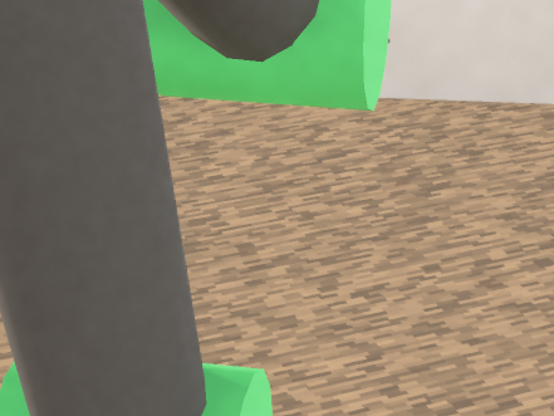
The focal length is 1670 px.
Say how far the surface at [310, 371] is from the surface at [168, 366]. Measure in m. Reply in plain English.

Straight-line distance, the surface at [310, 371] to the surface at [168, 366]: 2.186 m.

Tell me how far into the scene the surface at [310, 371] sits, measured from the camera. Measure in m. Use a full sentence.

The surface at [310, 371] is at a depth of 2.72 m.

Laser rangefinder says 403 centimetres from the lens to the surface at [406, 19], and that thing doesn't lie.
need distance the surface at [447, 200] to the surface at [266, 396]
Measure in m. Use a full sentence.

The surface at [447, 200] and the surface at [266, 396] are 2.93 m apart.

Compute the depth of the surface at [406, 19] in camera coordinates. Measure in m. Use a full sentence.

Measured from the camera, the surface at [406, 19] is 4.03 m away.

